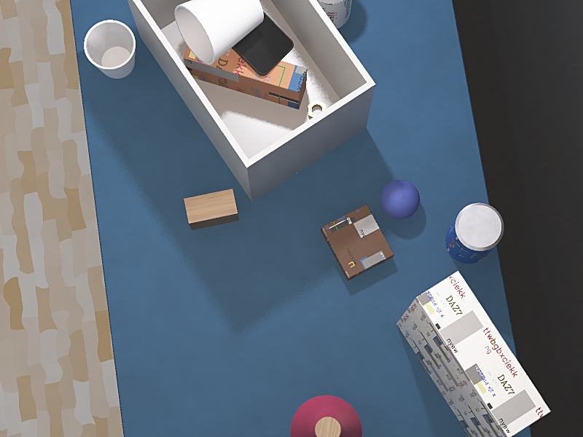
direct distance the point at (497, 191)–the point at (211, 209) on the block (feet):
2.5
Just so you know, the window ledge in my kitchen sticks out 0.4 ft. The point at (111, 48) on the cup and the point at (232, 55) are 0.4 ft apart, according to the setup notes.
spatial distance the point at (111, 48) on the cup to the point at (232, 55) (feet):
0.4
